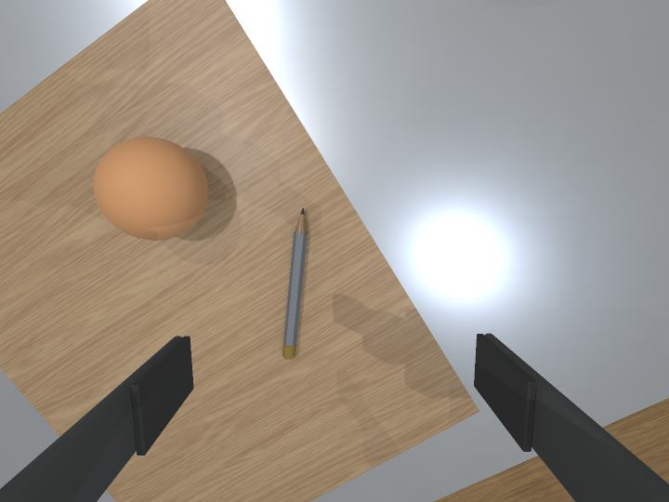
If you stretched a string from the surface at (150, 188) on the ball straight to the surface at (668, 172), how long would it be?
35.8 cm
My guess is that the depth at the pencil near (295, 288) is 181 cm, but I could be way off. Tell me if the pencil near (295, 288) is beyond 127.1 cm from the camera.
no
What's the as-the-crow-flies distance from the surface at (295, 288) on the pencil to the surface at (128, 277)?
13.4 cm
